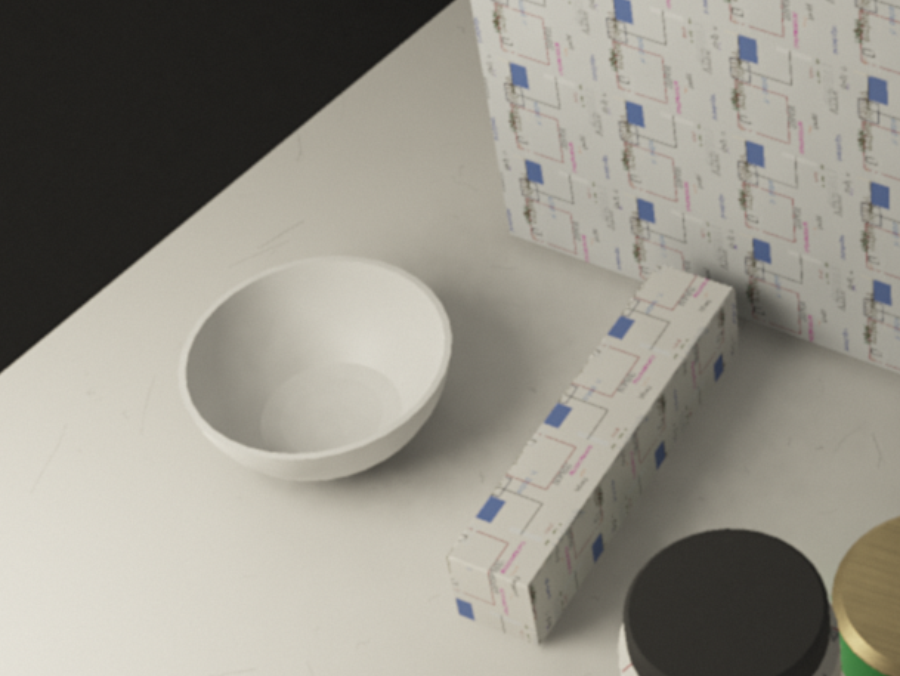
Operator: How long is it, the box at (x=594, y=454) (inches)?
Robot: 7
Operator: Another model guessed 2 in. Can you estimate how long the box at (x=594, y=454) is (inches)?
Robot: 7
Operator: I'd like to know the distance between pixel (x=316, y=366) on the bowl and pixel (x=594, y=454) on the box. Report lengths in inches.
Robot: 6
